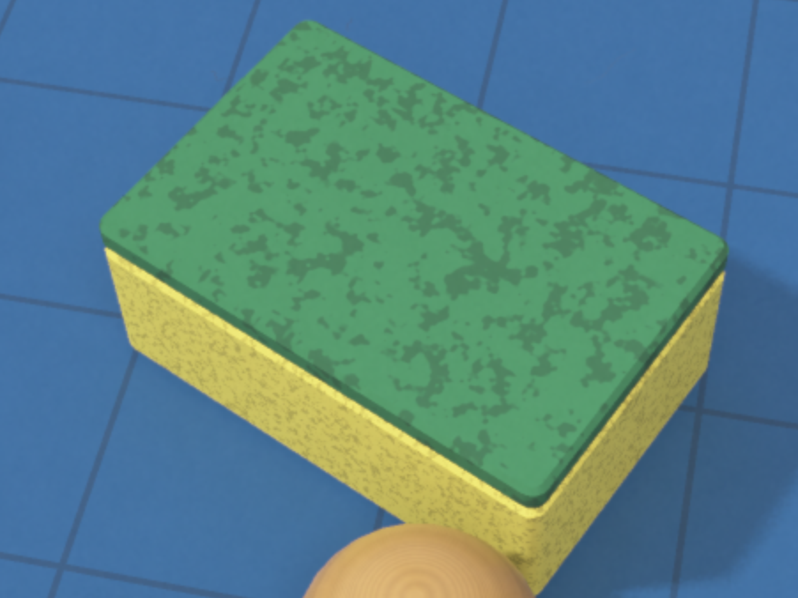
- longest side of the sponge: 4 inches
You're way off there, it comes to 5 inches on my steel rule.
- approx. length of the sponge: 5 inches
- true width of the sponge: 3 inches
